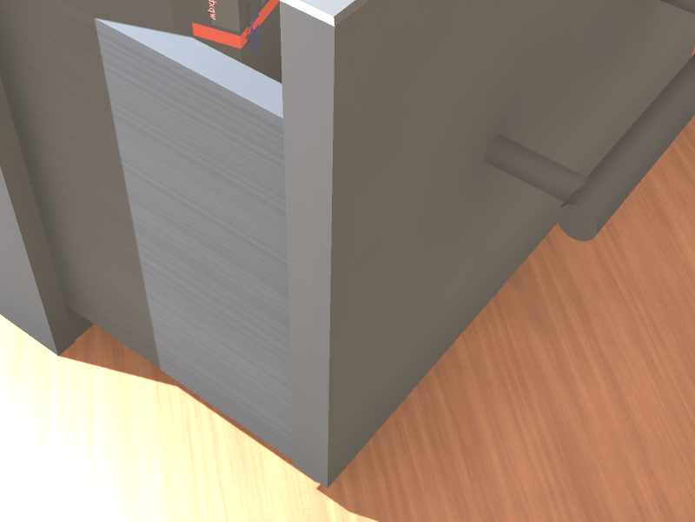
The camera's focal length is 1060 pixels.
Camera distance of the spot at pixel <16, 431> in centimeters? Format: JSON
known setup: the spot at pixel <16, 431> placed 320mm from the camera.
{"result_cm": 32}
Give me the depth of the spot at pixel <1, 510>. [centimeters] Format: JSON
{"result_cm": 30.3}
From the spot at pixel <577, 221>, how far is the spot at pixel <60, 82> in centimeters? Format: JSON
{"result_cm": 13}
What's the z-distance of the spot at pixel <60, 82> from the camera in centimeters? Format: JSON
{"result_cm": 25.6}
